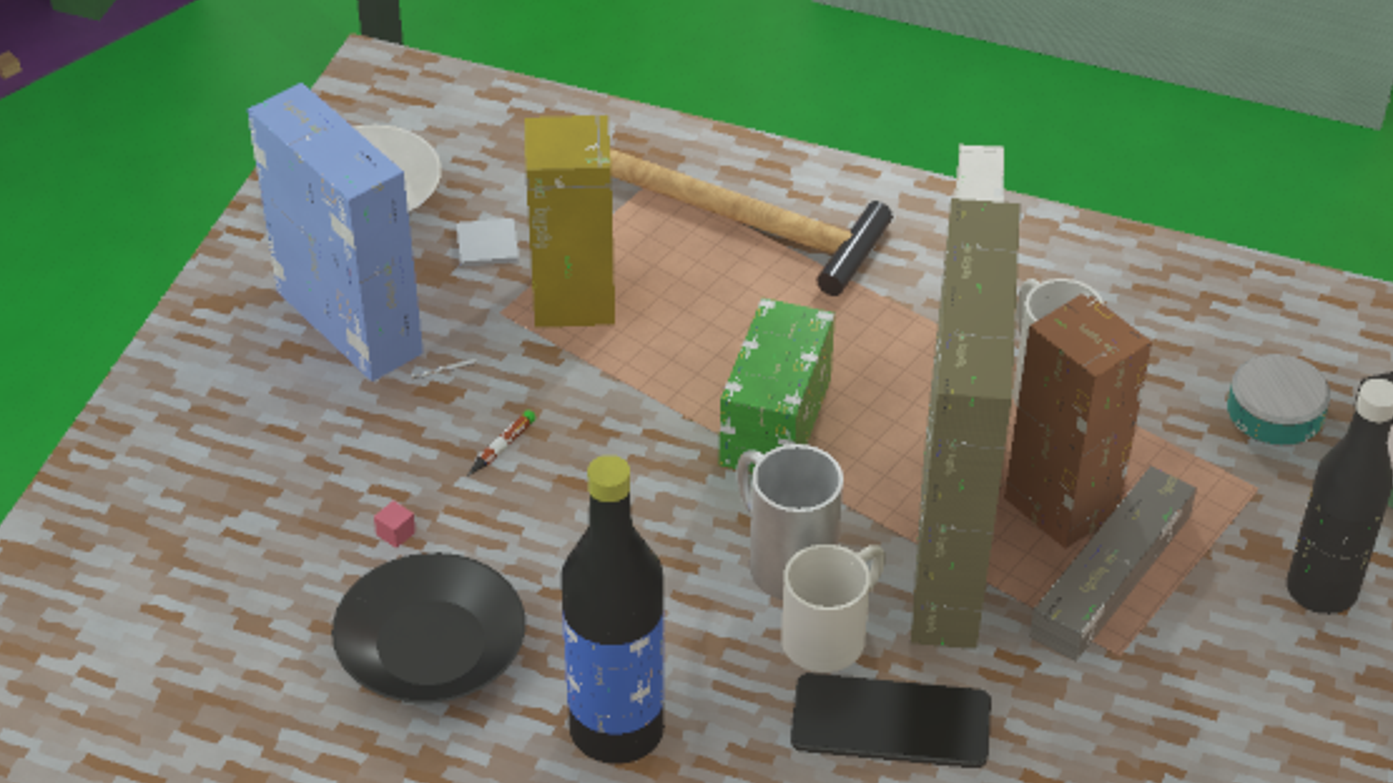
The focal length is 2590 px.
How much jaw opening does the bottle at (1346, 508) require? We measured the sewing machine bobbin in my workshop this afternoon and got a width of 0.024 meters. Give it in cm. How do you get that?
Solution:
Distance ≈ 203.9 cm
Edge pixels: (1312, 484), (1384, 507)
Span in the image = √((1384 - 1312)² + (507 - 484)²) = 76 px
Actual span = distance · span in the image / focal length = 203.9 · 76 / 2590 = 6.0 cm
